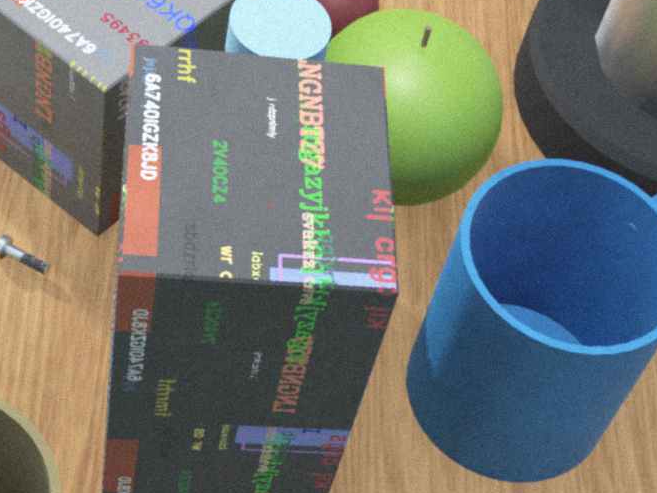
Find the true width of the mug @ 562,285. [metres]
Just about 0.079 m.
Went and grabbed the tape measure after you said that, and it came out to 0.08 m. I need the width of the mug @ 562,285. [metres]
0.08 m
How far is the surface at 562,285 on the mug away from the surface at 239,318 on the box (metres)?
I get 0.254 m.
